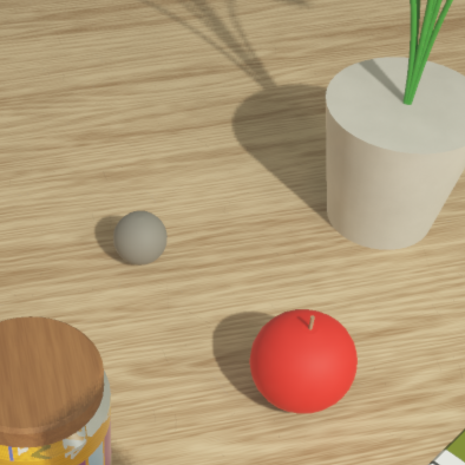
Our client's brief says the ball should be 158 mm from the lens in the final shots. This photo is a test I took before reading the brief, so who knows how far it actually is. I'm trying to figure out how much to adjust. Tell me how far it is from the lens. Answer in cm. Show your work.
Real span: about 3.8 cm
Endpoints: (121, 219), (159, 257)
Span in the image = sqrt((159 - 121)^2 + (257 - 219)^2) = 54 px
Focal length: about 1010 px
Depth = focal length * real span / span in the image = 1010 * 3.8 / 54 = 71.1 cm
